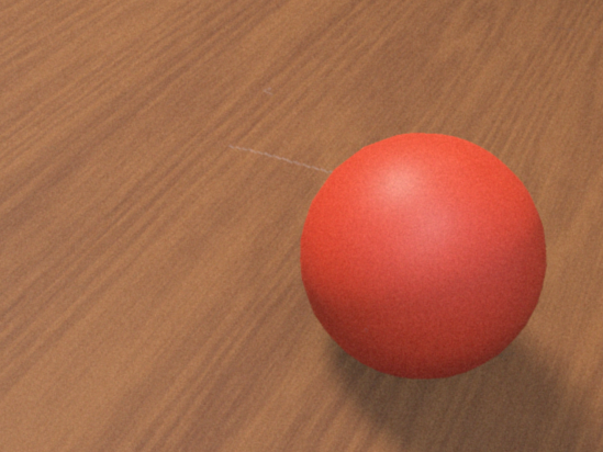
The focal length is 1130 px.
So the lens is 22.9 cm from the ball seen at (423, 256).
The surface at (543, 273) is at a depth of 24.6 cm.
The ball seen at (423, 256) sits 22.9 cm from the camera.
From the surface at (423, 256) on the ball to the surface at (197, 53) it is 14.5 cm.
